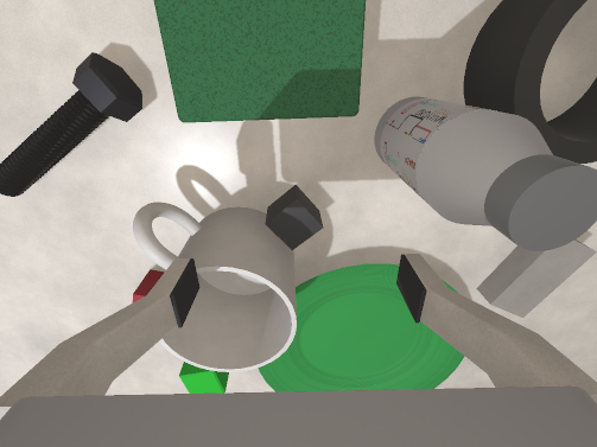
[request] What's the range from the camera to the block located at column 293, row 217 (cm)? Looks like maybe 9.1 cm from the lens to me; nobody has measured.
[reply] It's about 19.8 cm away.
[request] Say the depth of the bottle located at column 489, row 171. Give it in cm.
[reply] It's about 10.5 cm away.
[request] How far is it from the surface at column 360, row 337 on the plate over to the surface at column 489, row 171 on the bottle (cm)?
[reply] Straight line: 22.8 cm.
